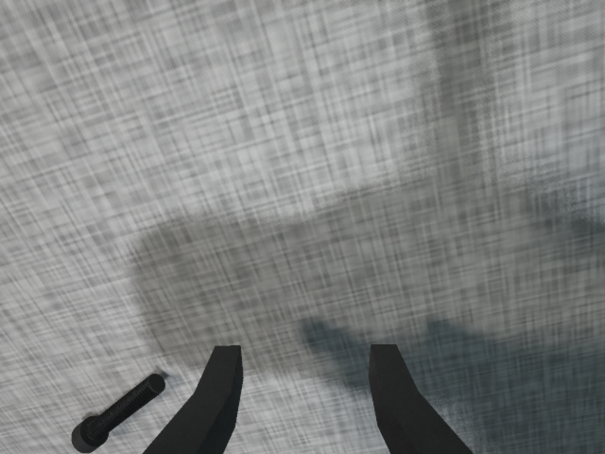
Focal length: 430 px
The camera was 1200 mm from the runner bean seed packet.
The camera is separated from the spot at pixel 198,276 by 147 mm.
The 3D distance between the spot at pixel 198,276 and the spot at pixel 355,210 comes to 58 mm.
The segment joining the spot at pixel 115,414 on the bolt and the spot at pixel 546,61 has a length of 186 mm.
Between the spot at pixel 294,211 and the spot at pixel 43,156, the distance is 77 mm.
